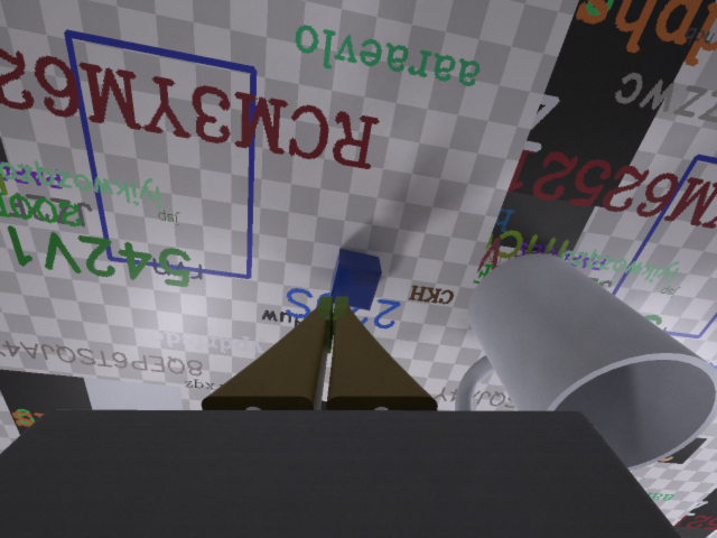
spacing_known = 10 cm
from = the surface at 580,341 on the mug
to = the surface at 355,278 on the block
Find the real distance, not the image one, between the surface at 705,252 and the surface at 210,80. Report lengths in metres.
around 0.285 metres

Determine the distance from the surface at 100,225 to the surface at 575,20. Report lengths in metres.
around 0.249 metres

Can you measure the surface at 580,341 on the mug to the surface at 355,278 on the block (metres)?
0.1 metres

